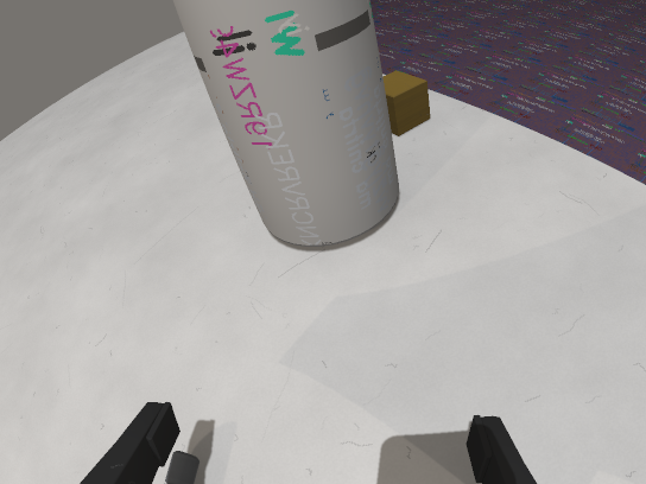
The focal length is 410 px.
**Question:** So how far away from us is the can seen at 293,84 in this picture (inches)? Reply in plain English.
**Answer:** Maybe 4.6 inches.

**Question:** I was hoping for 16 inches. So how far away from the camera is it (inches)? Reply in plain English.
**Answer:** Close to 4.6 inches.

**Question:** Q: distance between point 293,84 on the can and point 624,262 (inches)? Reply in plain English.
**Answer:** Close to 5.4 inches.

